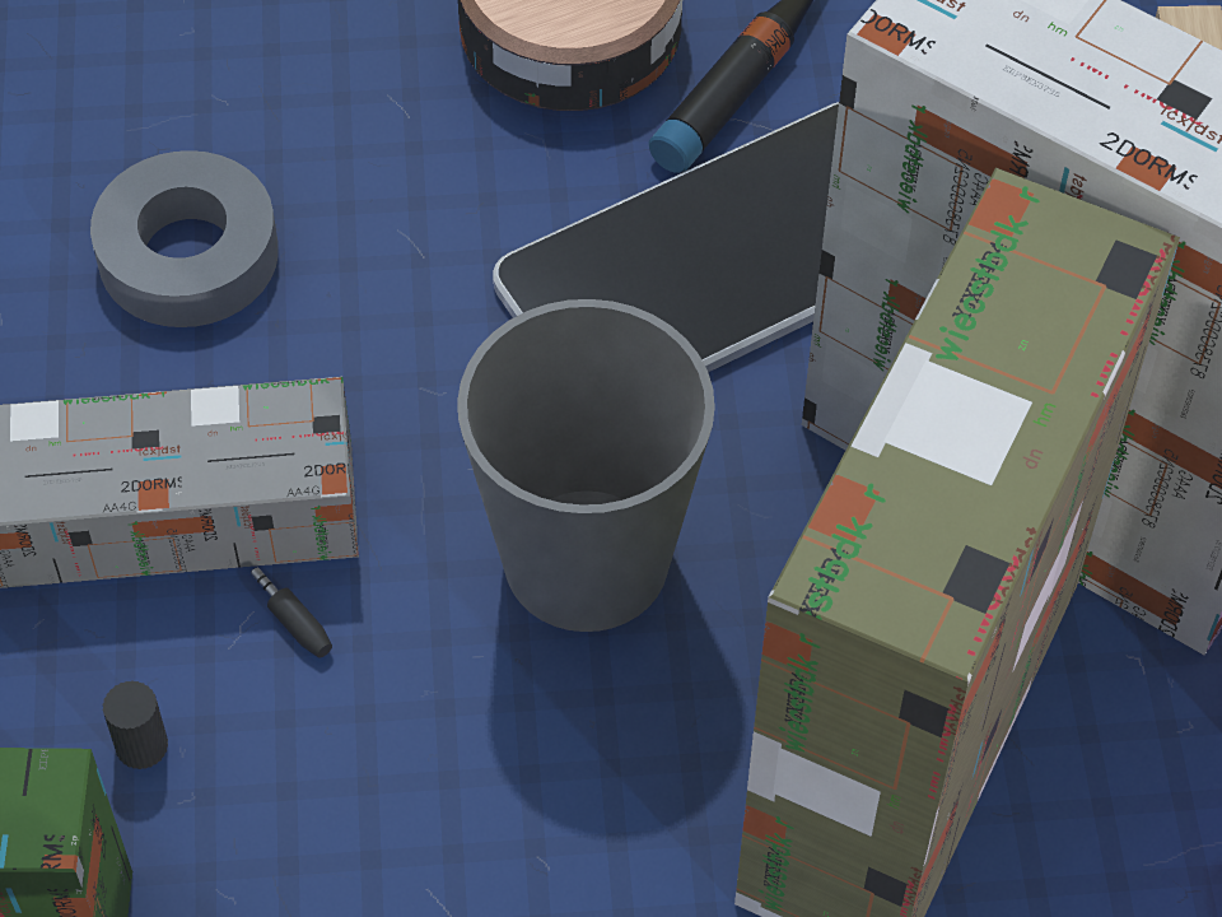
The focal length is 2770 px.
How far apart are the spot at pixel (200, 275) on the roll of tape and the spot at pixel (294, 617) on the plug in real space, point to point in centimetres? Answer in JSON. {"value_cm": 13.9}
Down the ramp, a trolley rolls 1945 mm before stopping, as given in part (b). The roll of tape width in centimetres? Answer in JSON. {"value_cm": 6.4}
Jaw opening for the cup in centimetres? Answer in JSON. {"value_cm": 7.5}
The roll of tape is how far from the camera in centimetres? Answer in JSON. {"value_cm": 97.8}
